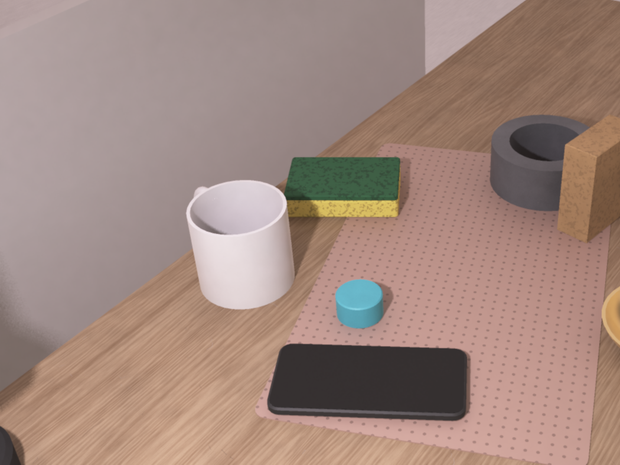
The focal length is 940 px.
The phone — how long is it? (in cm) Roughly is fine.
16 cm
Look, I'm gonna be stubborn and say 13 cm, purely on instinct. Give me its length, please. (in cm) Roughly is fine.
16 cm
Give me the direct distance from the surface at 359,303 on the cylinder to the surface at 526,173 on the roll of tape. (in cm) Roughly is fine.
24 cm
